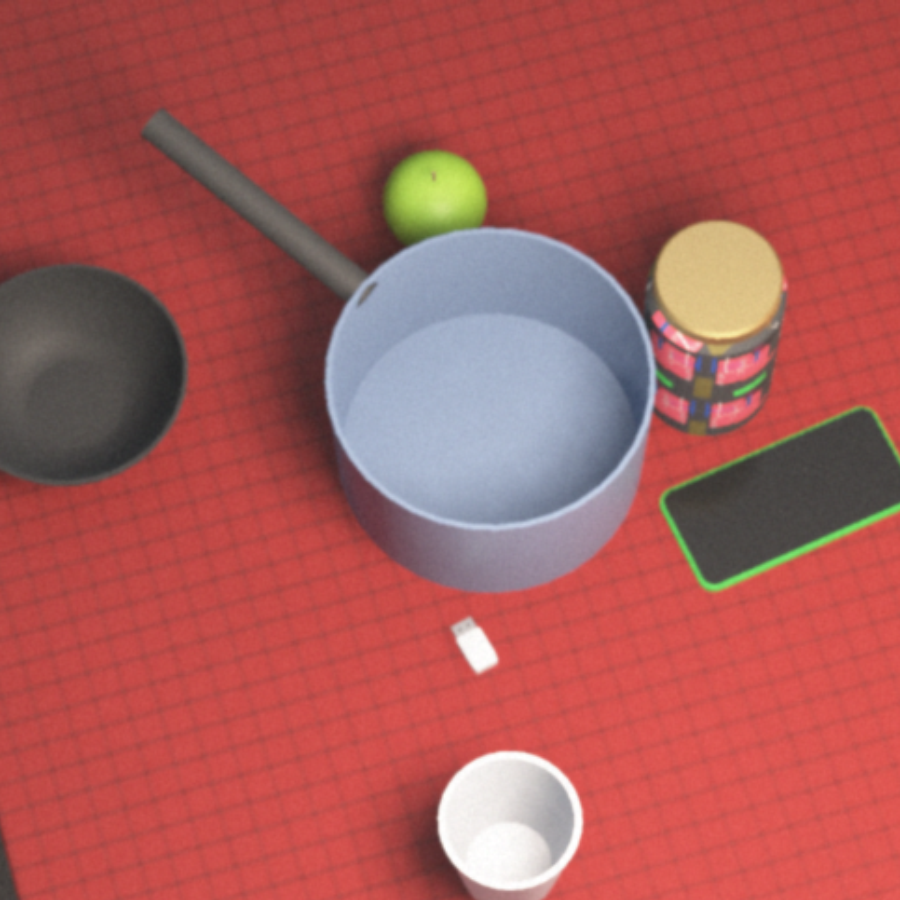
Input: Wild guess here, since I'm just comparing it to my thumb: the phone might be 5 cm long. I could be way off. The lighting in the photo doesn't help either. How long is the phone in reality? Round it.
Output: 15 cm.
